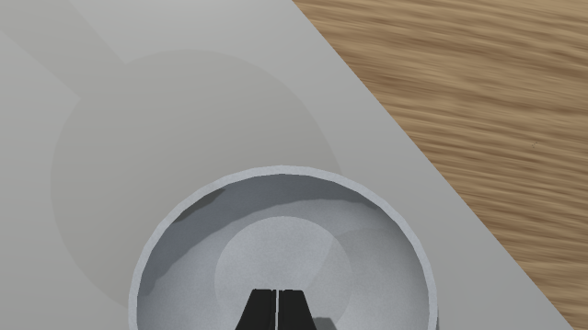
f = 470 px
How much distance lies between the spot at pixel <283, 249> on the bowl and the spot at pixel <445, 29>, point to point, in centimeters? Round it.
11 cm
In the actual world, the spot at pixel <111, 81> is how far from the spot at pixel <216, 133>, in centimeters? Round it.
5 cm
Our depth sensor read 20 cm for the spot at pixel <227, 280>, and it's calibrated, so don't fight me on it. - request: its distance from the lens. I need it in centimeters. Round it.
20 cm
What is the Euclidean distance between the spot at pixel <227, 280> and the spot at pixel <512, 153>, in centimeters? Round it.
13 cm
